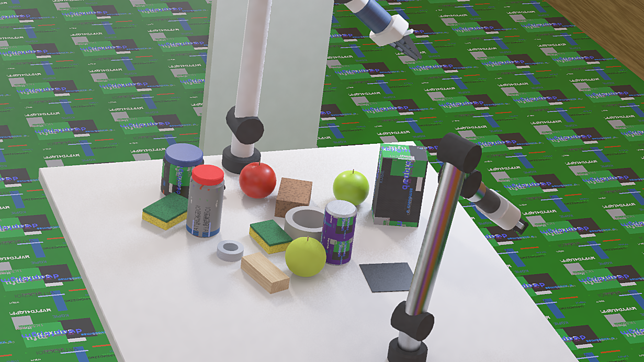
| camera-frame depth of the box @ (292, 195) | 14.3 feet. |
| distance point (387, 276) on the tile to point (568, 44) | 11.1 feet. |
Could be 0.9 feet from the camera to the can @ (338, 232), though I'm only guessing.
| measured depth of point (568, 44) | 24.4 feet. |
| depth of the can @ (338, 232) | 13.7 feet. |
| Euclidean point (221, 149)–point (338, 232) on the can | 6.6 feet. |
